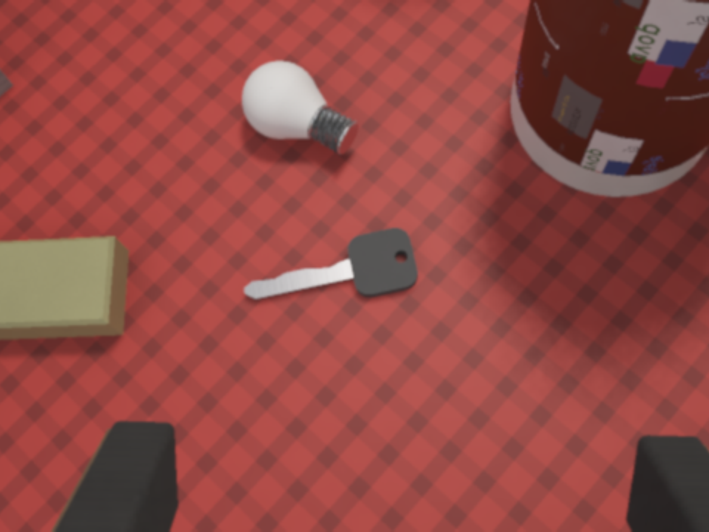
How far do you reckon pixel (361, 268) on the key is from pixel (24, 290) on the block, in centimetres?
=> 10.2
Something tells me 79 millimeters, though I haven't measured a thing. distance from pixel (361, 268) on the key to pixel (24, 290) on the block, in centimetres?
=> 10.2
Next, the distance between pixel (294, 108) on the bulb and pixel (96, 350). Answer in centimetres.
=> 9.7
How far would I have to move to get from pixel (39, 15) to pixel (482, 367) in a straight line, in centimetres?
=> 20.2
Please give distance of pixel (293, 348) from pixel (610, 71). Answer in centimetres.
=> 12
